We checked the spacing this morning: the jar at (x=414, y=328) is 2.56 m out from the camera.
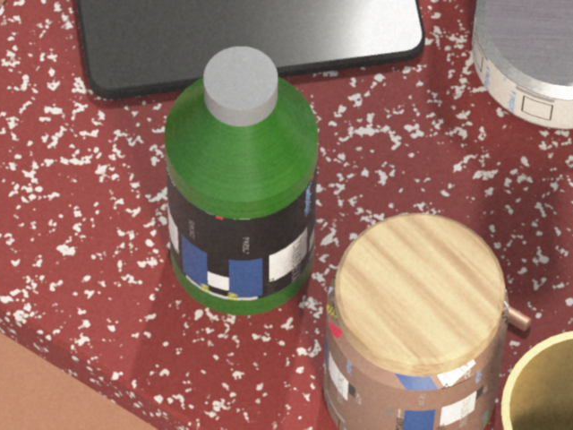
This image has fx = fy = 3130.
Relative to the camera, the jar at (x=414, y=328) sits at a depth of 2.56 m.
